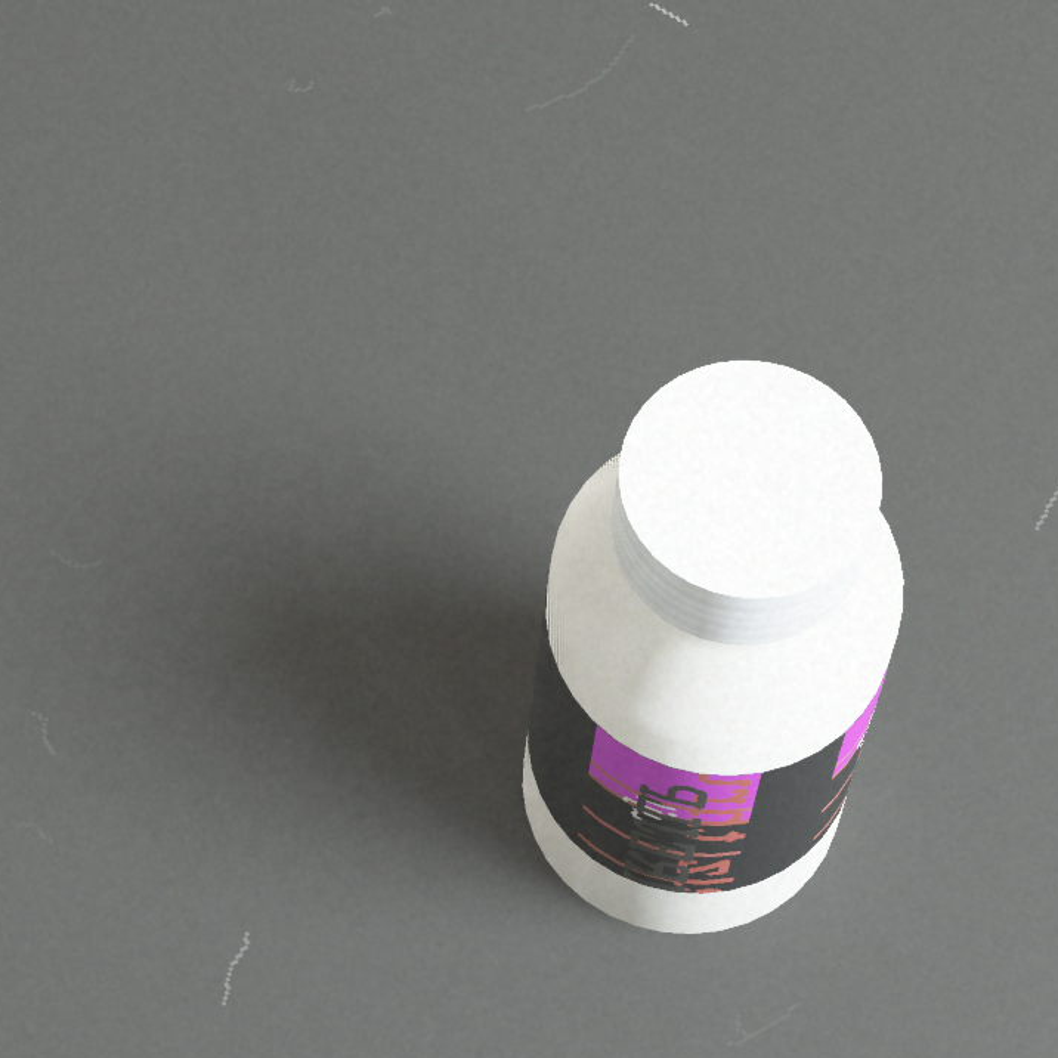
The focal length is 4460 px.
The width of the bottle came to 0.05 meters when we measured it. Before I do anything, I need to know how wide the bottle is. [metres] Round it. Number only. 0.05
